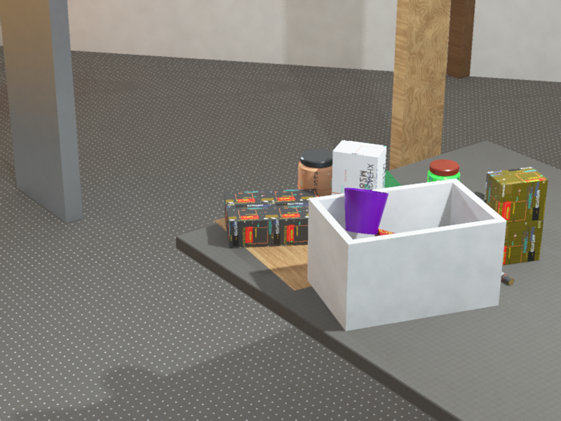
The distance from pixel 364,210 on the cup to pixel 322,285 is 0.16 m.
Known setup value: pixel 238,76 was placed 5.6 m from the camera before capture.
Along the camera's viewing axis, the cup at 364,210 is 2.09 m out.
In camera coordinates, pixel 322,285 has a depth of 2.13 m.
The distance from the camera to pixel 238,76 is 5.6 m.
